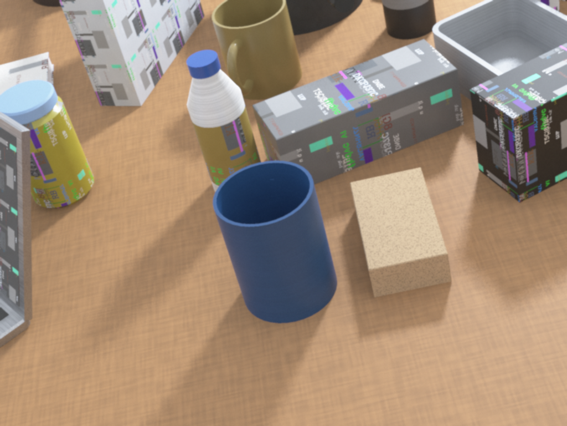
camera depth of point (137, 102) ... 118.4 centimetres
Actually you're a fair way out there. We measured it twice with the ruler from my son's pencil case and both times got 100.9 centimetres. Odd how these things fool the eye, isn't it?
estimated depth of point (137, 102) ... 100.9 centimetres
